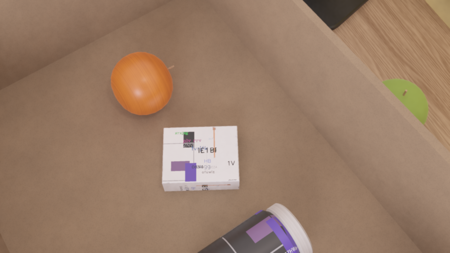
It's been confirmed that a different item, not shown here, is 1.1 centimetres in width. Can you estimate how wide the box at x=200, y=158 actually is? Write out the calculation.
Distance from the camera ≈ 60.4 cm
Endpoints: (162, 159), (238, 157)
Size in pixels = √((238 - 162)² + (159 - 157)²) = 76 px
Focal length ≈ 520 px
Real size = distance from the camera × size in pixels / focal length = 60.4 × 76 / 520 = 8.8 cm
